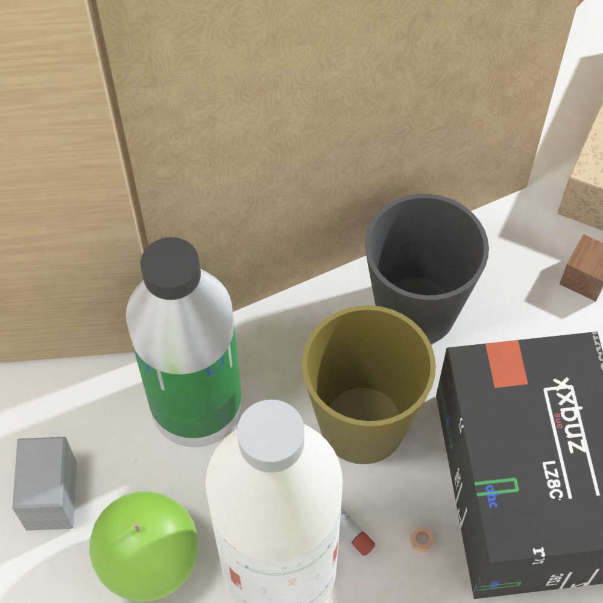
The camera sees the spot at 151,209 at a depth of 68 centimeters.
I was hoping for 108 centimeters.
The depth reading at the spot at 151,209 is 68 centimeters.
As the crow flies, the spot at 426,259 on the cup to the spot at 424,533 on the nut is 18 centimeters.
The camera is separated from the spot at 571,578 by 71 centimeters.
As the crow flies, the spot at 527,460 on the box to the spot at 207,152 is 25 centimeters.
